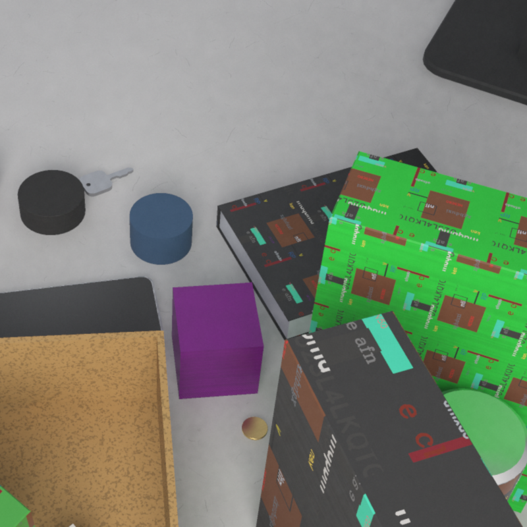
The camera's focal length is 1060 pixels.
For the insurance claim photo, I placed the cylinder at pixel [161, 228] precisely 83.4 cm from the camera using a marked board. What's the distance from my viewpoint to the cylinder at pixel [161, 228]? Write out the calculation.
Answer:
Distance from the camera ≈ 83.4 cm, as given
Answer: 83.4 cm
